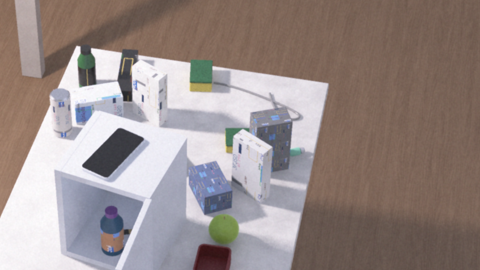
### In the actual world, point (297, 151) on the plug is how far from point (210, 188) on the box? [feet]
Roughly 1ft.

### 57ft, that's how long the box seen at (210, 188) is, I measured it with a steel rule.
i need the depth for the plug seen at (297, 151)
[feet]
Roughly 11.3ft.

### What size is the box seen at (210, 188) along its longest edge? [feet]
I think there's been a mix-up: it looks like 0.4ft, not 57ft.

